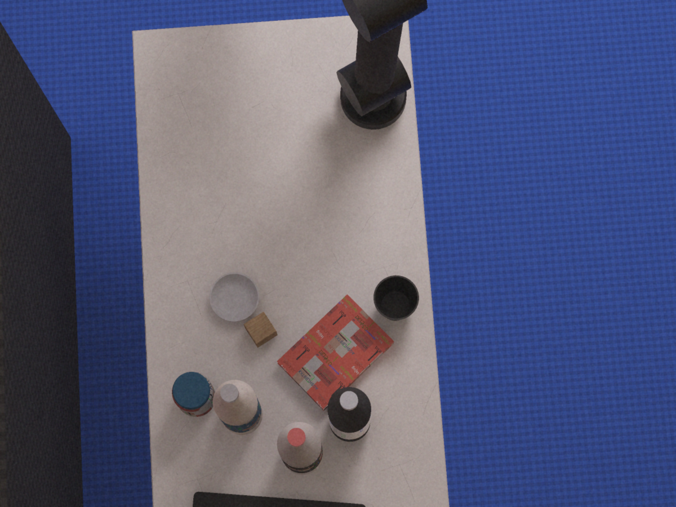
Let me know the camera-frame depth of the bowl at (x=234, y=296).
Looks like 2.97 metres.

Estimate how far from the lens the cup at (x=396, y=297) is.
Maybe 2.97 metres.

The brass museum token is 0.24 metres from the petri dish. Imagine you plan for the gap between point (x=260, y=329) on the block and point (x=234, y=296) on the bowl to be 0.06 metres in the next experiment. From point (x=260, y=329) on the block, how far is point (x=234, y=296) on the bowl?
Roughly 0.1 metres.

